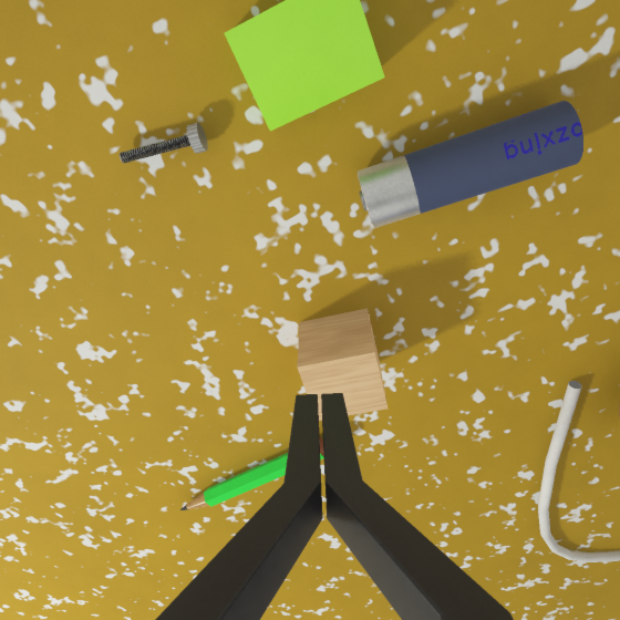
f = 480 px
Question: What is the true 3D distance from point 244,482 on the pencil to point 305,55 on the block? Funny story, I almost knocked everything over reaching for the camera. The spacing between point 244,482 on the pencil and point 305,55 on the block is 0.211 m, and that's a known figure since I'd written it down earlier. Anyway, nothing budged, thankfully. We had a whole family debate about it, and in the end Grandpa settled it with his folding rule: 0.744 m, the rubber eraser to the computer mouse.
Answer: 0.211 m

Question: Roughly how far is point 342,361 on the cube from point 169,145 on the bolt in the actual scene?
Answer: 0.1 m

